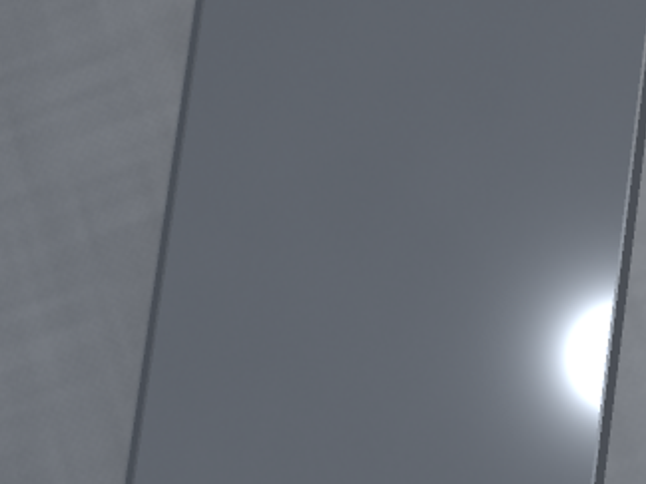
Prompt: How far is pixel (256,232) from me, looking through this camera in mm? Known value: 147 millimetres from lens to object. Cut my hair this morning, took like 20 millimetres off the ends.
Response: 147 millimetres

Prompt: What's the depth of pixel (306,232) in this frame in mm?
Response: 146 millimetres

